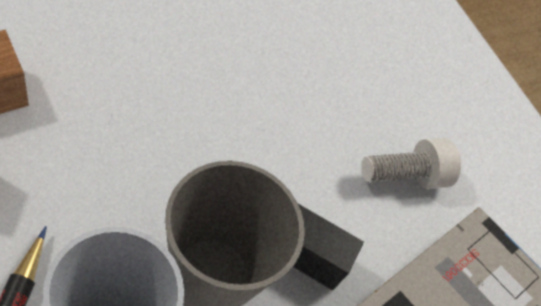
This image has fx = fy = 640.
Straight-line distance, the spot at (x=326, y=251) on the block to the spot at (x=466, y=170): 7 inches.
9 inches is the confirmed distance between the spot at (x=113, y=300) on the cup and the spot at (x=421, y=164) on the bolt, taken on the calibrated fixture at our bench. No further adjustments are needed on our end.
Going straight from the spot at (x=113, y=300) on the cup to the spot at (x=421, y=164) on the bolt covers 9 inches.
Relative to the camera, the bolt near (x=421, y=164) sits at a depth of 18 inches.
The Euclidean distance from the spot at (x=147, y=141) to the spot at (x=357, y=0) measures 9 inches.
